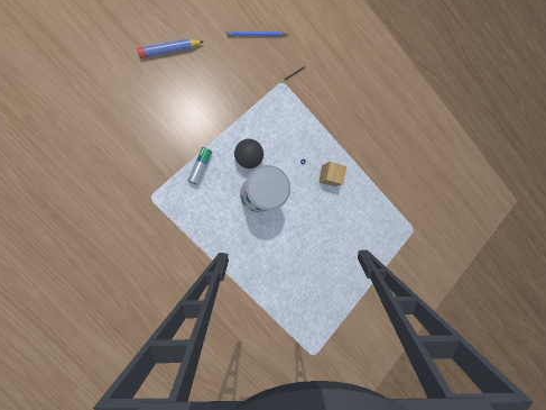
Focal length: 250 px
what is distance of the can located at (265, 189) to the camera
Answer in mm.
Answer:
408 millimeters.
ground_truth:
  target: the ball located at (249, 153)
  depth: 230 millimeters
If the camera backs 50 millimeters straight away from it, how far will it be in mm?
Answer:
280 millimeters.
